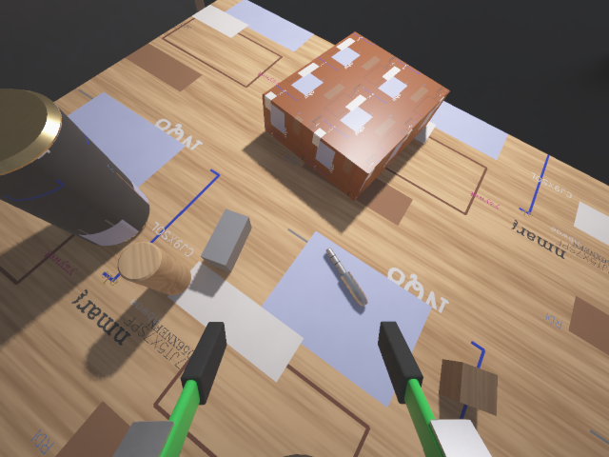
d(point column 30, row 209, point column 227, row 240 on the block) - 13 centimeters
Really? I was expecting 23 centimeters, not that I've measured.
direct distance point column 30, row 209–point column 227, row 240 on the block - 13 centimeters
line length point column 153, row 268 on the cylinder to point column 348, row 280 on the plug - 16 centimeters
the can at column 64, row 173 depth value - 16 centimeters
